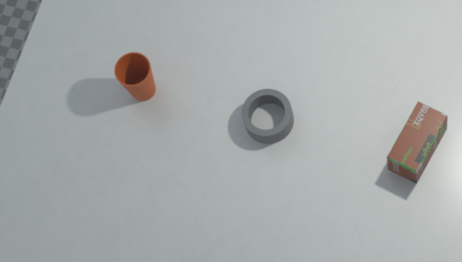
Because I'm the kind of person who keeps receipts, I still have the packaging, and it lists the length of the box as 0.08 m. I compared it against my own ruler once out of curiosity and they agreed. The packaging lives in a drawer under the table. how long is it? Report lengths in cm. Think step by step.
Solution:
Actual size ~ 8.0 cm (given)
So the length is 8.0 cm.
